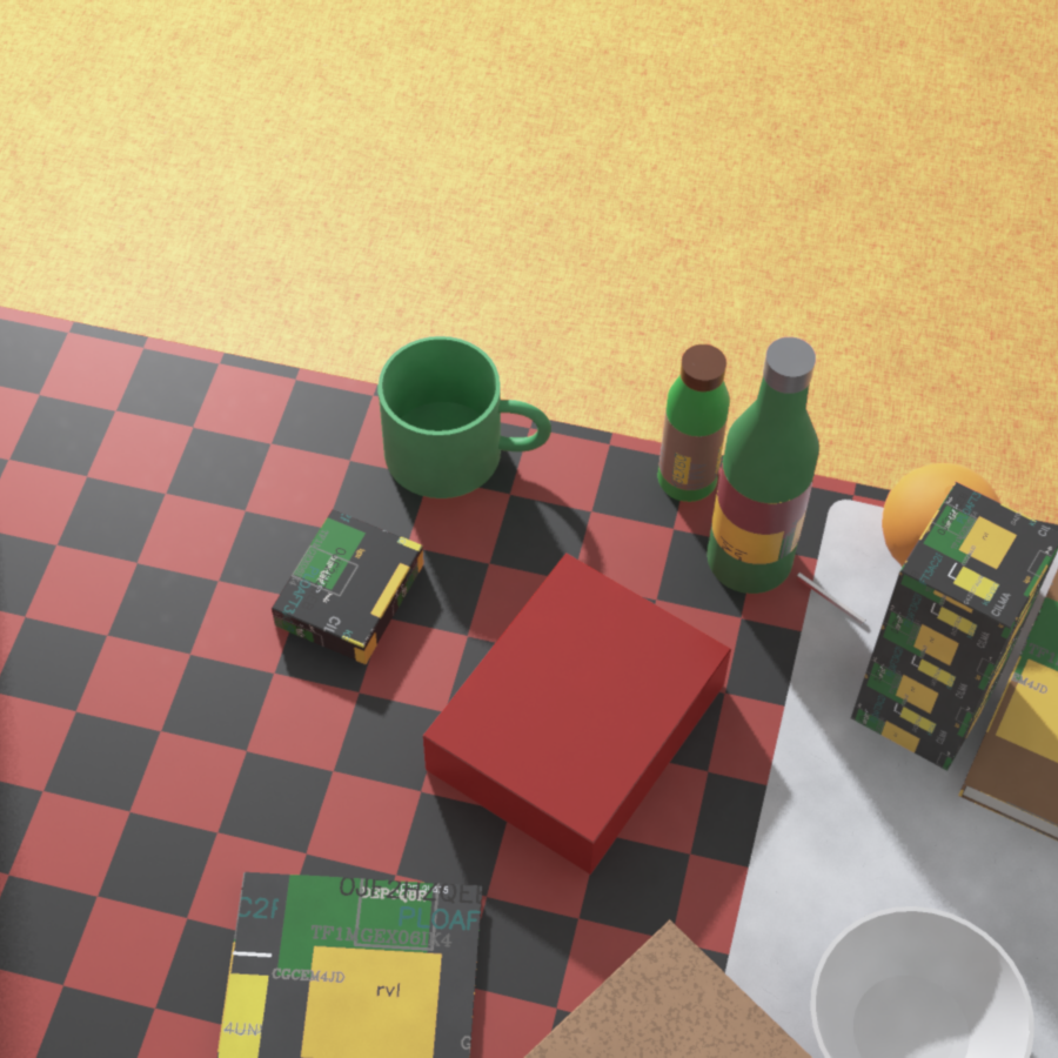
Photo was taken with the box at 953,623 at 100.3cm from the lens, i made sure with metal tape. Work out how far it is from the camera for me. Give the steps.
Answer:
Depth: about 100.3 cm (as stated)
Answer: 100.3 cm
